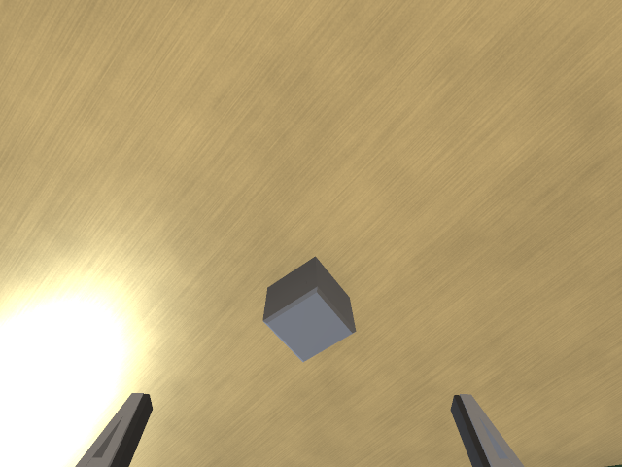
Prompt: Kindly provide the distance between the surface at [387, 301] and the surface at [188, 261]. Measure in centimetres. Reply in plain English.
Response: Around 10 cm, point to point.

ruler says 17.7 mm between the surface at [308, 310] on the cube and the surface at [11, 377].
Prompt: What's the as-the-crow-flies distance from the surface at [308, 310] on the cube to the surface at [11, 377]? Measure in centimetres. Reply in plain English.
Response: I think there's been a mix-up: it looks like 17.7 cm, not 17.7 mm.

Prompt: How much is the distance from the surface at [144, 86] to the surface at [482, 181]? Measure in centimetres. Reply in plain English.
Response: They're about 14.7 cm apart.

